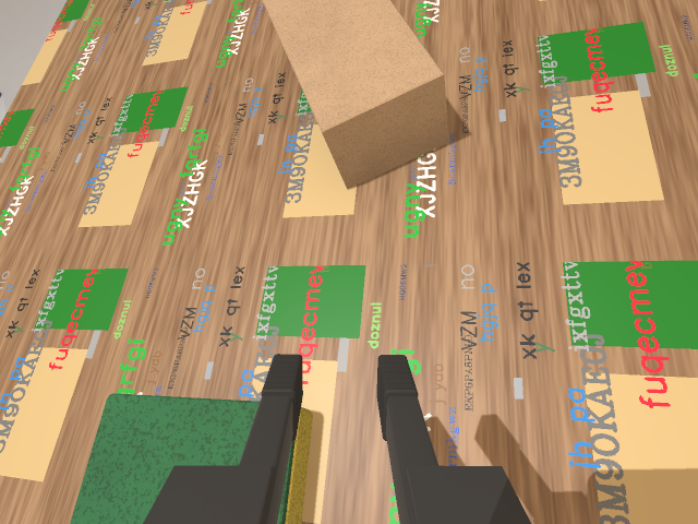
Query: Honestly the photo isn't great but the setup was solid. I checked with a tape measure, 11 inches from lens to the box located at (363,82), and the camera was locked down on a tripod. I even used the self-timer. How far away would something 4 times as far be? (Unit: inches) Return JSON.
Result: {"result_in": 44}
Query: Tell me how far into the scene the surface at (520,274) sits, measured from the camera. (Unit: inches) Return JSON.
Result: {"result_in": 10.5}
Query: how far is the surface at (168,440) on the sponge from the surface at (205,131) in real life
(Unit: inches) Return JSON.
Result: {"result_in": 10.5}
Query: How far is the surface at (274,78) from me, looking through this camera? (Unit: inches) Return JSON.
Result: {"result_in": 15.8}
